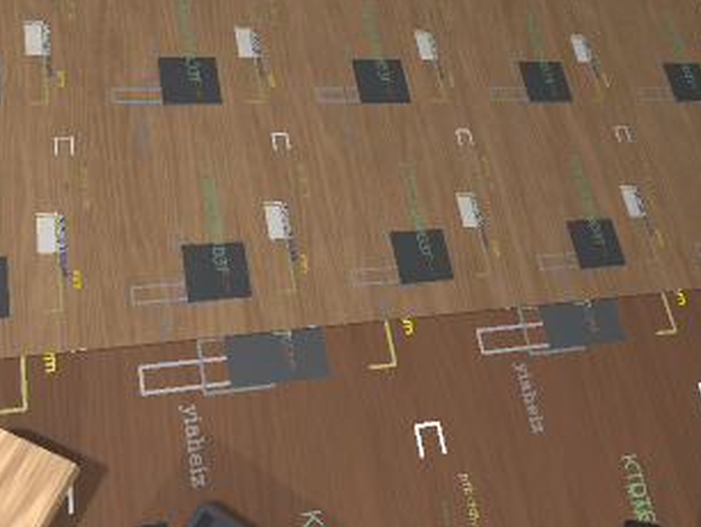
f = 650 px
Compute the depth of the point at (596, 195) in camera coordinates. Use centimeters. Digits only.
142.7
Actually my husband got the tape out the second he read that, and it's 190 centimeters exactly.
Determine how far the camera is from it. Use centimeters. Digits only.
190
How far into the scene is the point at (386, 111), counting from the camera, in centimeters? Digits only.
180.7
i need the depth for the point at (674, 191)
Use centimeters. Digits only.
199
